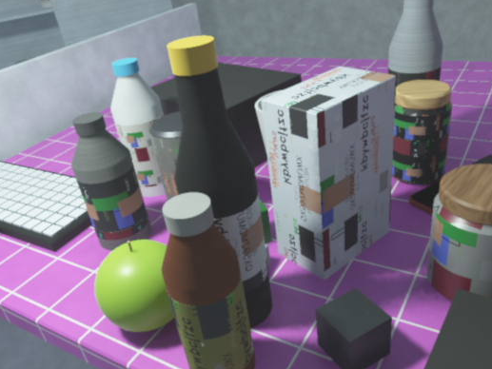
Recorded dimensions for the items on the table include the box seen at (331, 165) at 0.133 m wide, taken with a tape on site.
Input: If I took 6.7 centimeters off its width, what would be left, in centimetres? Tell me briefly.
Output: Going by the figure you gave, it's 6.6 centimeters.
